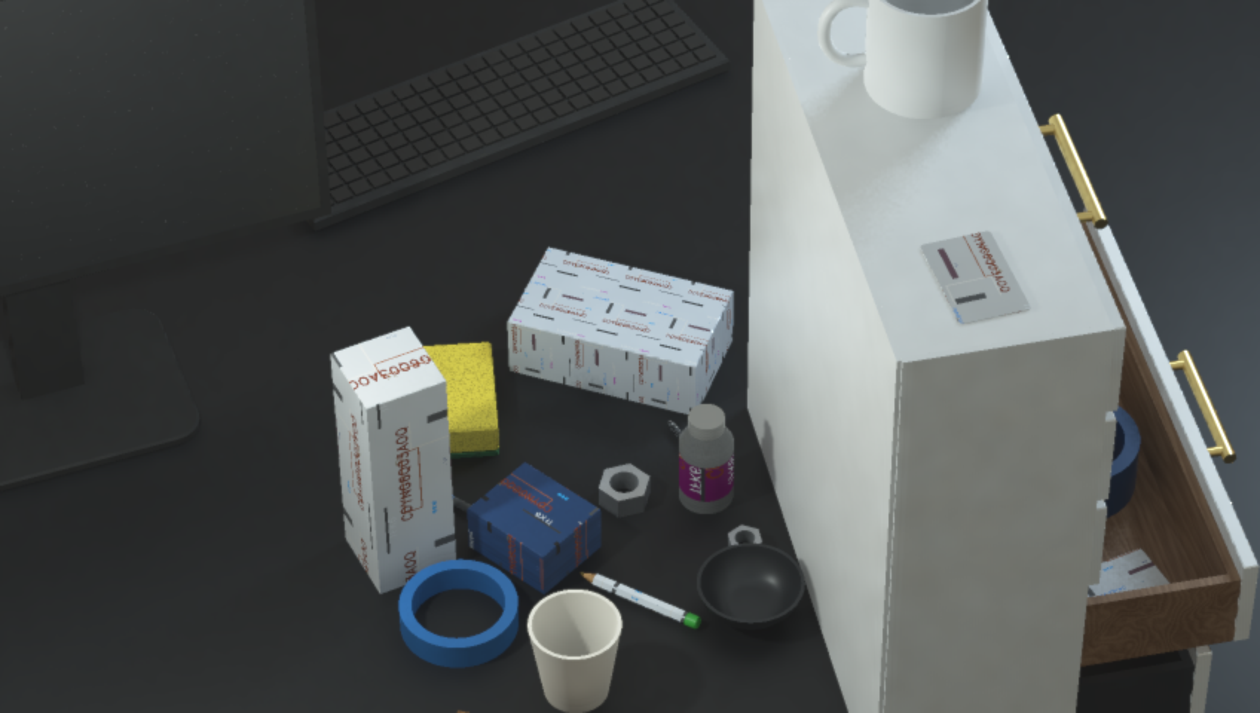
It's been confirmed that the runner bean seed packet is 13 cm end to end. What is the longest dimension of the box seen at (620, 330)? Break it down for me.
Depth ≈ 351.0 cm
Edges: (516, 306), (724, 356)
Apparent span = √((724 - 516)² + (356 - 306)²) = 214 px
Focal length ≈ 4100 px
True span = depth × apparent span / focal length = 351.0 × 214 / 4100 = 18.3 cm
